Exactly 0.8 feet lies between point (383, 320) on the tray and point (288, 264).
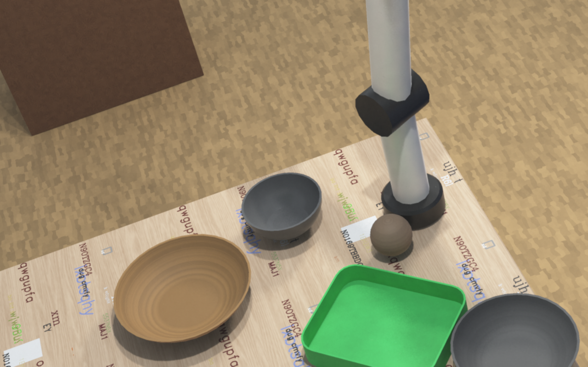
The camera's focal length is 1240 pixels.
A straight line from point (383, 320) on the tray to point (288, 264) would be 0.8 feet long.
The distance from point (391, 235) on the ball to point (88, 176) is 7.8 feet.
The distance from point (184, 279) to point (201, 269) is 0.1 feet.
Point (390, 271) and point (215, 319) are 1.1 feet apart.
